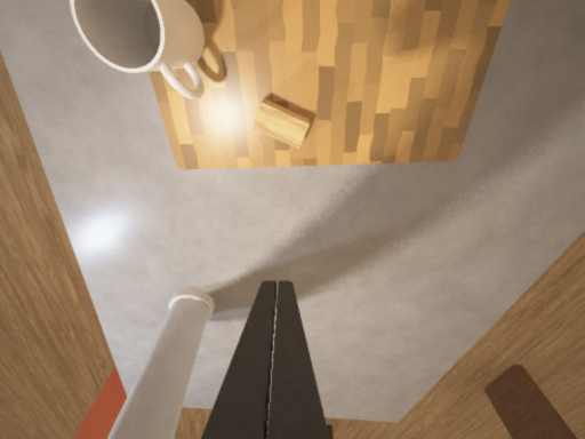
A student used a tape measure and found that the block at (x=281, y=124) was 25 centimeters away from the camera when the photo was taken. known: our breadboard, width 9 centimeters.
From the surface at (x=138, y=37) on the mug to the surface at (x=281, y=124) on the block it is 14.2 centimeters.
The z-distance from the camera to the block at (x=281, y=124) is 25 centimeters.
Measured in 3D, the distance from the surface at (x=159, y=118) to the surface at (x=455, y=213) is 38 centimeters.
